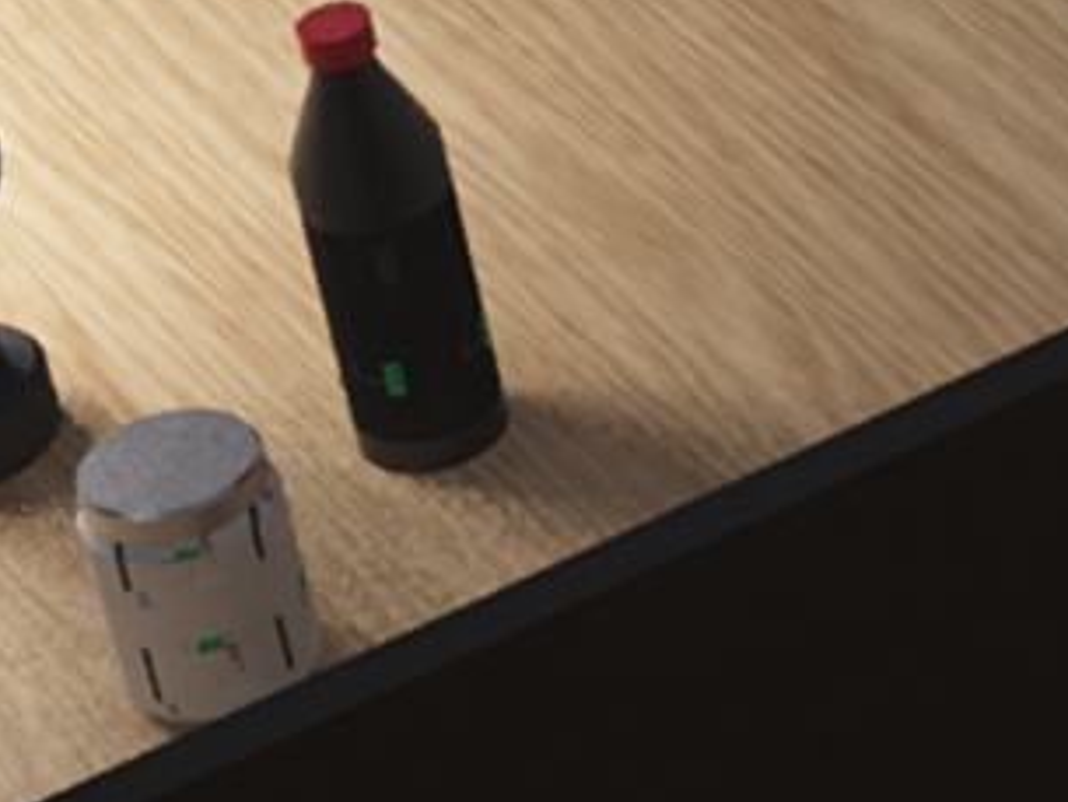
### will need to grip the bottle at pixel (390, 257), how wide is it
~0.06 meters

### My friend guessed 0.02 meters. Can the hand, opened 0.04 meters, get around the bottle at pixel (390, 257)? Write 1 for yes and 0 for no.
0

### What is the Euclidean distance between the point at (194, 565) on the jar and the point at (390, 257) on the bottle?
~0.17 meters

